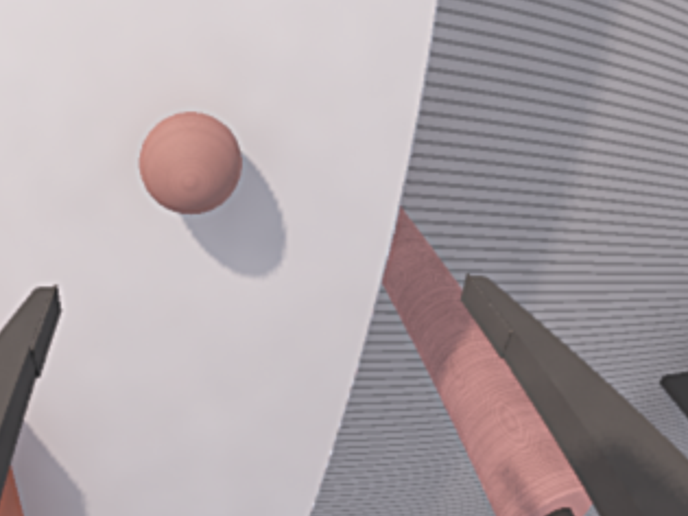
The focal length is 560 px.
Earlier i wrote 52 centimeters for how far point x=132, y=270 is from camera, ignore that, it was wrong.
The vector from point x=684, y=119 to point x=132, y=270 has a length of 142 centimeters.
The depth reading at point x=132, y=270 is 25 centimeters.
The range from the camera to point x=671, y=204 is 134 centimeters.
